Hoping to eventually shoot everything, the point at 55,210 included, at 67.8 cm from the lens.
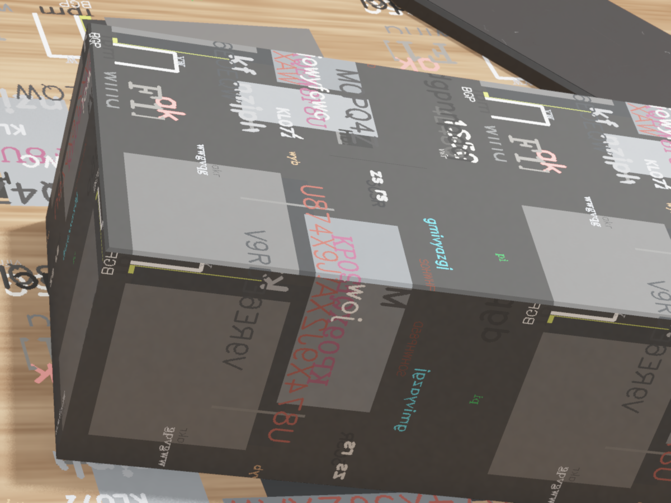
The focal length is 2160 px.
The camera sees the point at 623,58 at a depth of 76.9 cm.
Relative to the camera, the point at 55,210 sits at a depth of 60.1 cm.
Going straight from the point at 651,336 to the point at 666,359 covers 0.9 cm.
